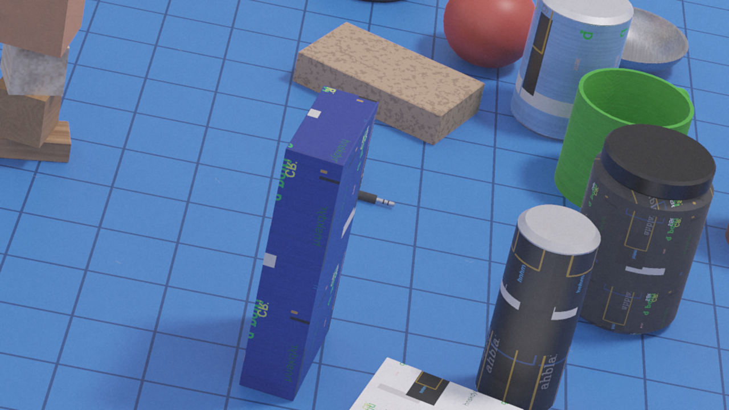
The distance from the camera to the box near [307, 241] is 1.44 m.
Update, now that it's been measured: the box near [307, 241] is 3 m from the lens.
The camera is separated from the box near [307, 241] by 3 m.
